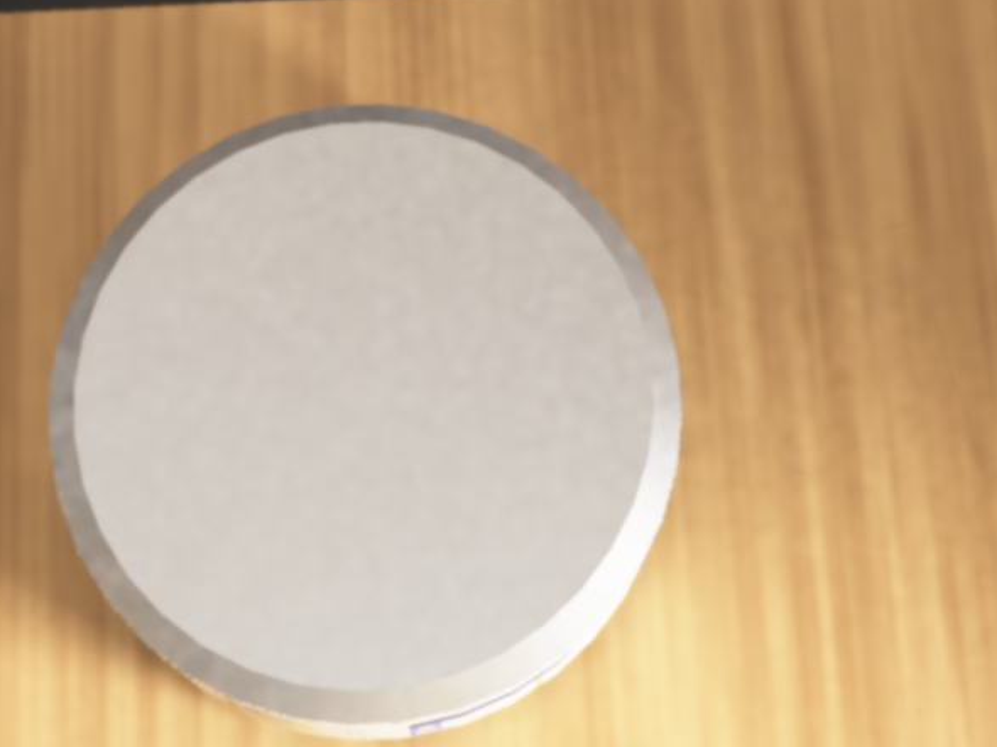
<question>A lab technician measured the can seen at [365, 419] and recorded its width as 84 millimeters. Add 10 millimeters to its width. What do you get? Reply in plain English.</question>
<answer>That comes to 94 millimeters.</answer>
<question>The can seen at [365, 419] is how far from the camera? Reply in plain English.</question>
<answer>Depth: 312 millimeters.</answer>
